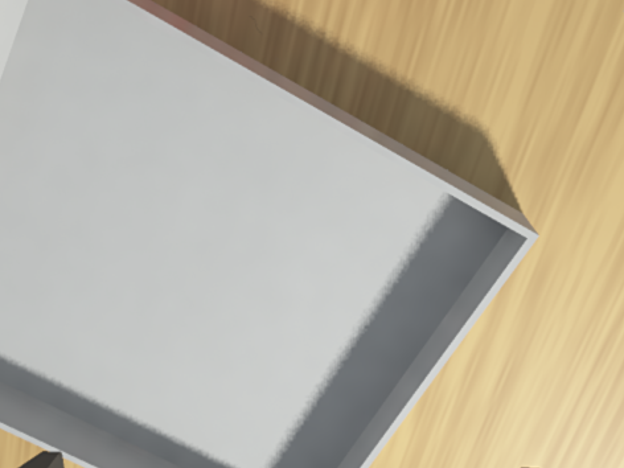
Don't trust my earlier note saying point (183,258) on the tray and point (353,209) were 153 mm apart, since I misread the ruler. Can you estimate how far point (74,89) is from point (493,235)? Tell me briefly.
About 167 mm, straight-line.

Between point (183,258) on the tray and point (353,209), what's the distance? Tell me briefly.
~72 mm

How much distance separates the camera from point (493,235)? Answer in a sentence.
The depth is 250 mm.

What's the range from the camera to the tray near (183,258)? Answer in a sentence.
It's about 263 mm away.

